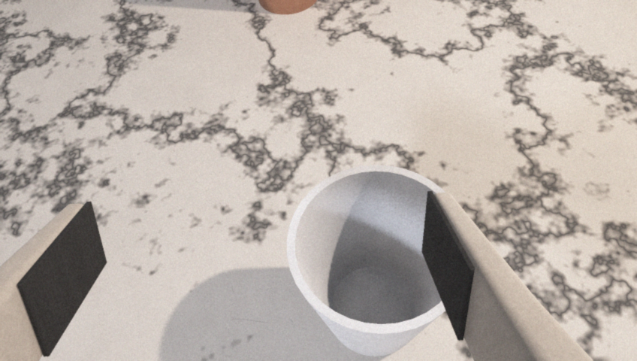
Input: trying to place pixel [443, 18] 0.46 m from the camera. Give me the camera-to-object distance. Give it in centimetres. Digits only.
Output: 34.3
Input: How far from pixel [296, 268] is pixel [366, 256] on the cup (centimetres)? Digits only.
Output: 7.4
